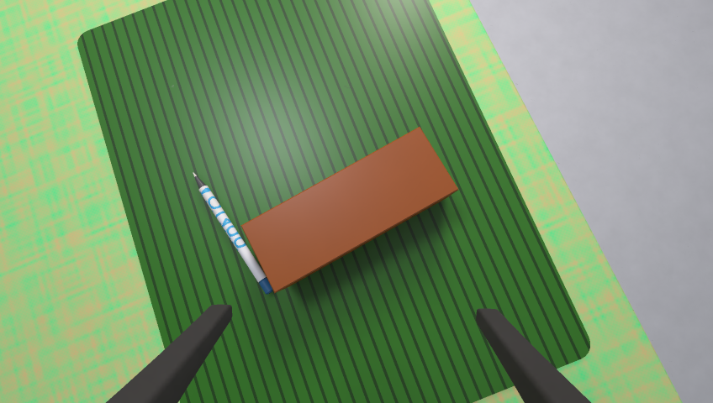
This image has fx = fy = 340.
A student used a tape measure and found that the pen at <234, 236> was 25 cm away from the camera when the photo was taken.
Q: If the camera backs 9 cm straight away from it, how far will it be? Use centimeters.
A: 34 cm
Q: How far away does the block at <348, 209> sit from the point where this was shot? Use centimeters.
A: 21.6 cm
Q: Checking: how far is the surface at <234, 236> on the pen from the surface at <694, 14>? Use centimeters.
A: 143.9 cm
